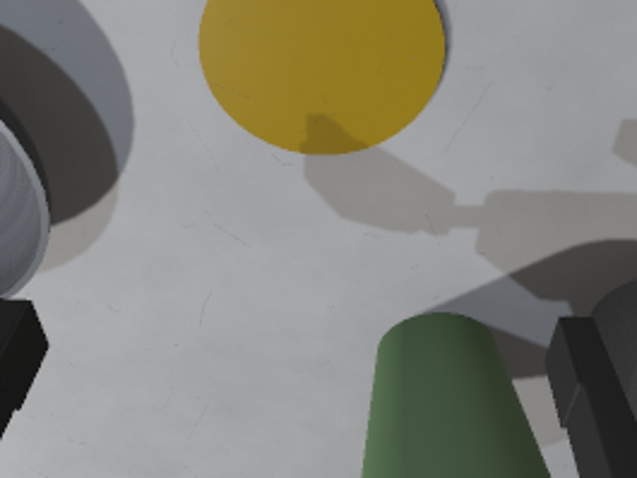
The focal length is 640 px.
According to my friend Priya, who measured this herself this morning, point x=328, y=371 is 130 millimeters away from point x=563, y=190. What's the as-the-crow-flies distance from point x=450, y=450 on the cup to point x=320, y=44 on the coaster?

Roughly 132 millimeters

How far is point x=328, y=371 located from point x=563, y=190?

130 millimeters

